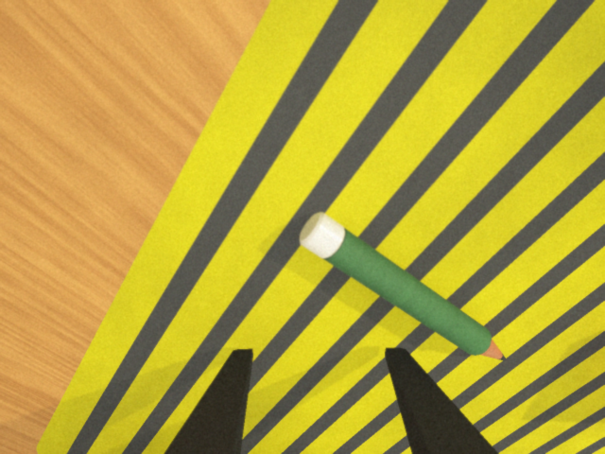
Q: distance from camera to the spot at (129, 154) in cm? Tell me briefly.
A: Approximately 9.1 cm.
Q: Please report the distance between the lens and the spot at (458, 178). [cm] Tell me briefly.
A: 9.7 cm from the camera.
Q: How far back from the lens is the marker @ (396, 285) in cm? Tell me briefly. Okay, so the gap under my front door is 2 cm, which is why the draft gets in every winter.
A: The depth is 9.9 cm.
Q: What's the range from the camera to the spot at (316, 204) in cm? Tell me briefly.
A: That's 9.9 cm.
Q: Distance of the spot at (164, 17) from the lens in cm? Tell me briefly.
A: Estimated at 7.7 cm.
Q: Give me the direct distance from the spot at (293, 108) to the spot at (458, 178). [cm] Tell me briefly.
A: Close to 5.8 cm.
